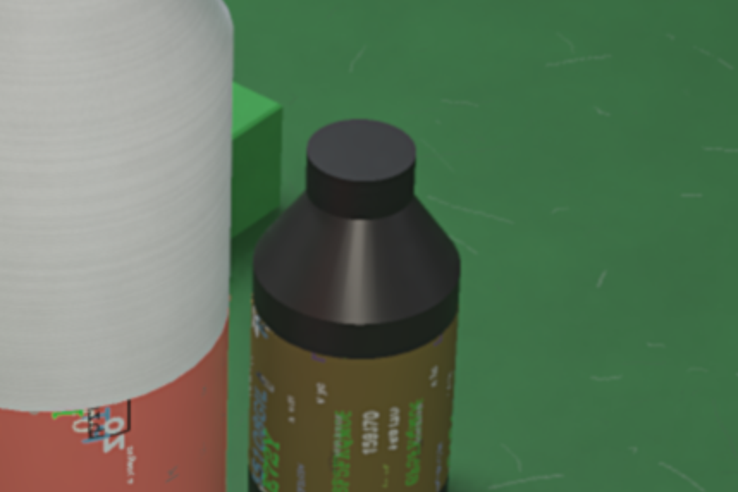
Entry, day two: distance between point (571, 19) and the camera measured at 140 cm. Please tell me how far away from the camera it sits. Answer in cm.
140 cm.
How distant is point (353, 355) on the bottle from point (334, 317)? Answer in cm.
1.3 cm
